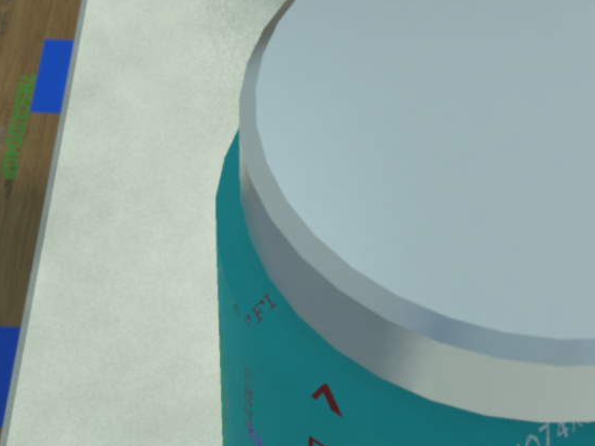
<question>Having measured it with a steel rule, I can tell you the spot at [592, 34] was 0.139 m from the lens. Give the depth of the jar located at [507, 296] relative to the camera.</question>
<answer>0.12 m</answer>
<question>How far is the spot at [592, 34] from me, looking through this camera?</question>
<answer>0.139 m</answer>
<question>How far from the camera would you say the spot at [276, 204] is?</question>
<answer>0.126 m</answer>
